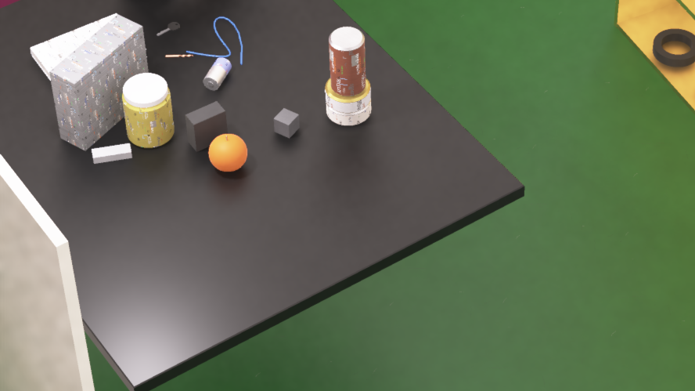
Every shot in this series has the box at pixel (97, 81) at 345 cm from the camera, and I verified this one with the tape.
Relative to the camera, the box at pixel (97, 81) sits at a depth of 345 cm.
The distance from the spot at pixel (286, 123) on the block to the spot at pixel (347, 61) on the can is 16 cm.
